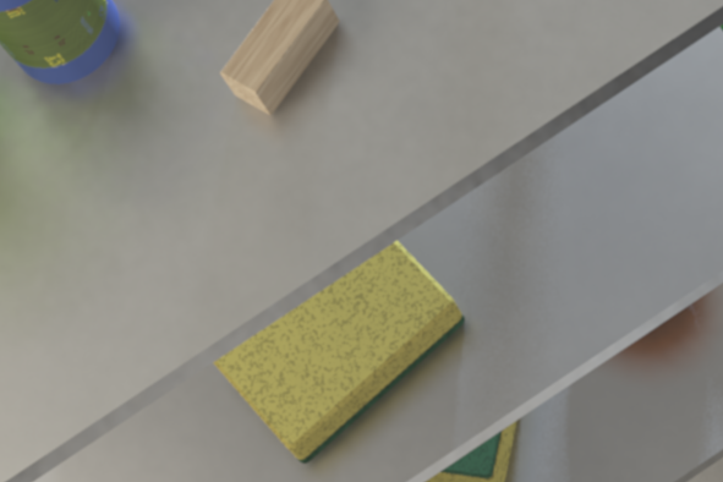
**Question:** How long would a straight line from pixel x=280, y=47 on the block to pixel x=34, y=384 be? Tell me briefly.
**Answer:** About 16.4 cm, straight-line.

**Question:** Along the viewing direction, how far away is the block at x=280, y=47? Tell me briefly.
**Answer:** About 88.4 cm from the camera.

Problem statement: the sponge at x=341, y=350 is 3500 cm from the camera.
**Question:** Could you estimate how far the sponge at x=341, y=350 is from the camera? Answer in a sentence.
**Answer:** It looks closer to 108.2 cm, so I'd double-check that 3500 cm.

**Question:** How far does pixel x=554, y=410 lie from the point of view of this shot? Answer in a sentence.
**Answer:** Its depth is about 132.2 cm.

